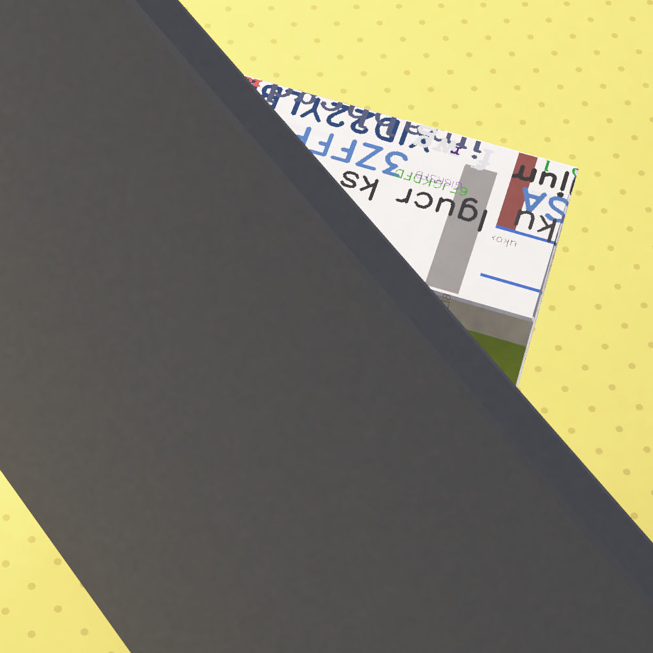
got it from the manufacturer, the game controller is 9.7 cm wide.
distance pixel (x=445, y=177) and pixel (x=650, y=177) 28.7 cm
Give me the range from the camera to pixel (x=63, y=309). 50 cm
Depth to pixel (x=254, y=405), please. 41.3 cm
